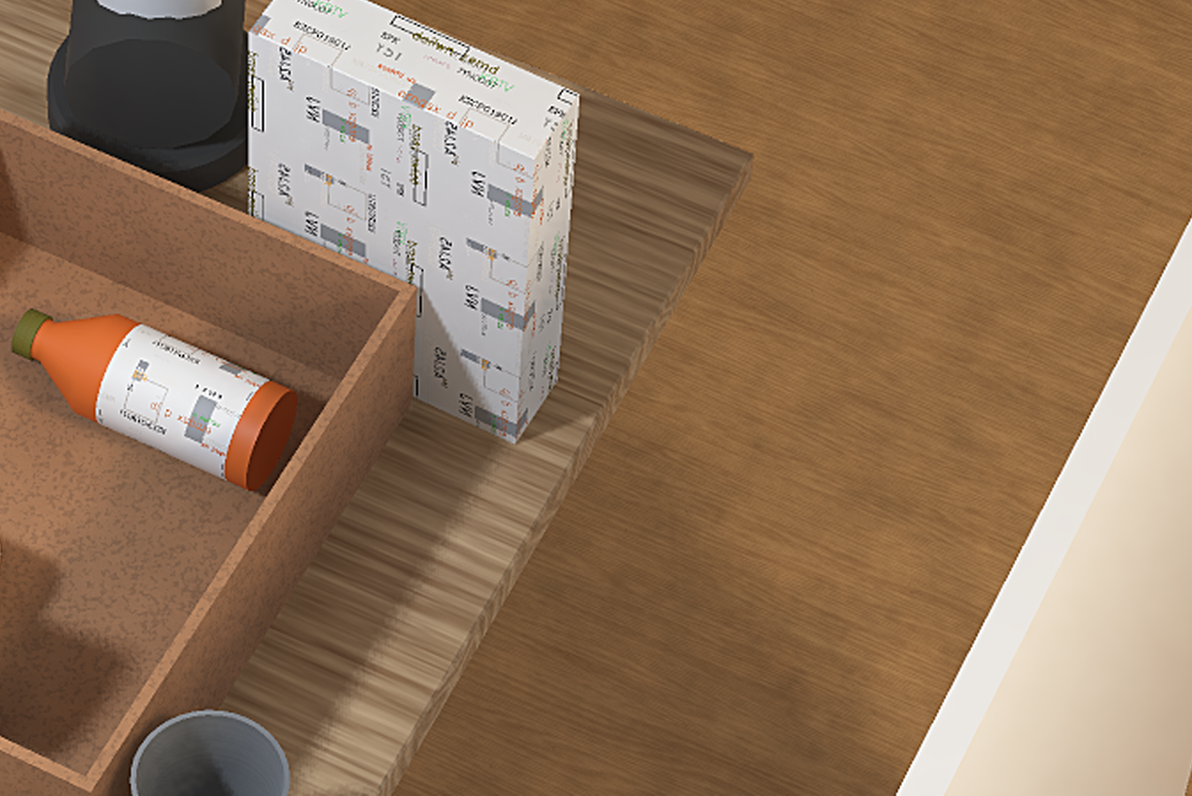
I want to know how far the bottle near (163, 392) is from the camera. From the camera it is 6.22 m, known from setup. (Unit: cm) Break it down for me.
Distance = 622.0 cm (as stated)
There's nothing to calculate: the depth is 622.0 cm.
